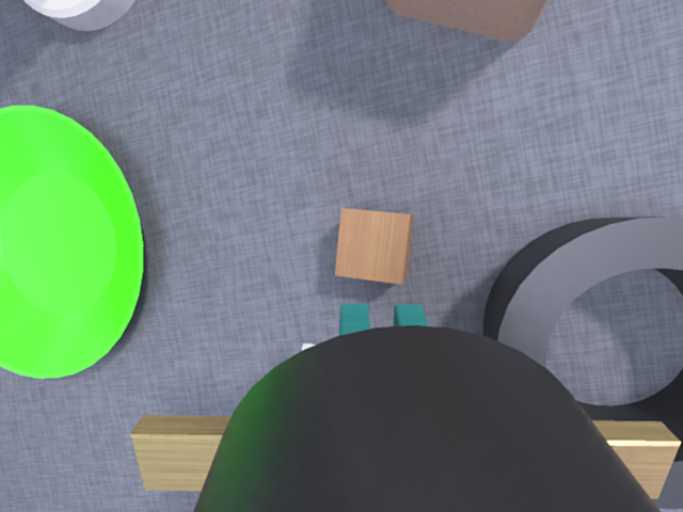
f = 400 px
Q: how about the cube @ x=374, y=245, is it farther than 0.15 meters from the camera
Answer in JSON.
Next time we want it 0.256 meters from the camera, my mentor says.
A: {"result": true}
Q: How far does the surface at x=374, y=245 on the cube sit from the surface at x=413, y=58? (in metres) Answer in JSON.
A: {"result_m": 0.103}
